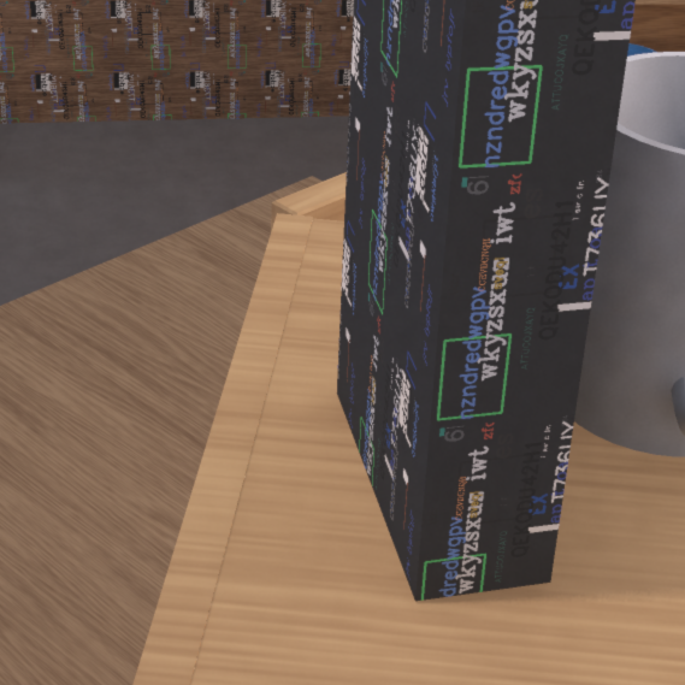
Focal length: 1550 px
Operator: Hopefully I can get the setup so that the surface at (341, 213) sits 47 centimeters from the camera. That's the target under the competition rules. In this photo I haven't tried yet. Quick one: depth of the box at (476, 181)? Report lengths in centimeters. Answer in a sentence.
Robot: It's 33.1 cm away.
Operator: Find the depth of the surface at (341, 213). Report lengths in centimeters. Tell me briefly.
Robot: Maybe 58.3 cm.
